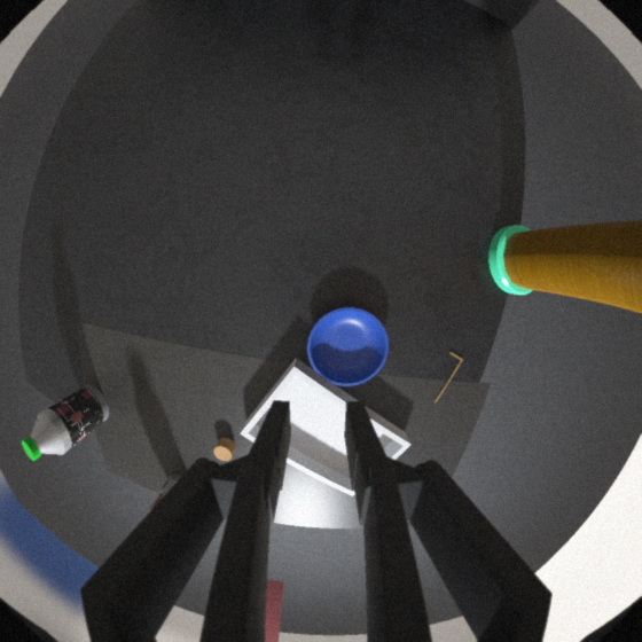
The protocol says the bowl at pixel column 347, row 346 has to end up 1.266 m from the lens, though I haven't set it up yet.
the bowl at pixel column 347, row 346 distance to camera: 0.292 m
